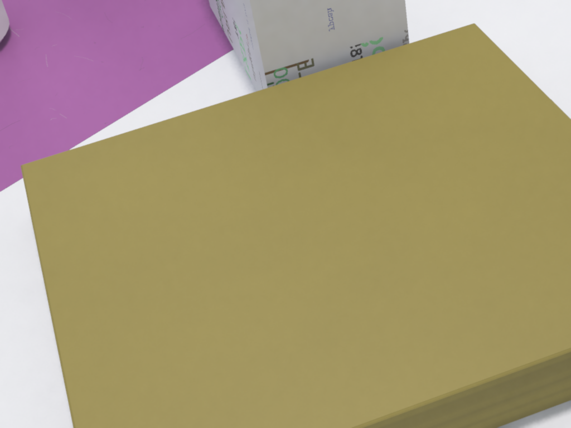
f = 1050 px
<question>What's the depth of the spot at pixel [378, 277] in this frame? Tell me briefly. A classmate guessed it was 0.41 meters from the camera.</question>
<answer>0.35 meters from the camera.</answer>
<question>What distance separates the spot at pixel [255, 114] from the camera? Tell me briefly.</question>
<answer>About 0.44 meters.</answer>
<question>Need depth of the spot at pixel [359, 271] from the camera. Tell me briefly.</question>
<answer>Around 0.35 meters.</answer>
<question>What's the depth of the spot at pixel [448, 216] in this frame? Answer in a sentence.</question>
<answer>It's roughly 0.37 meters from the lens.</answer>
